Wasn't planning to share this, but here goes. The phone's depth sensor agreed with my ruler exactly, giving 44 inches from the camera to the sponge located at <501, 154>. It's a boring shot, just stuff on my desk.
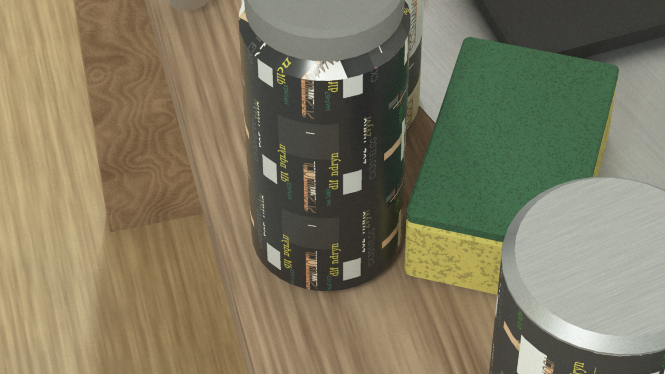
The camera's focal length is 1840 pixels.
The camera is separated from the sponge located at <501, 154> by 44 inches.
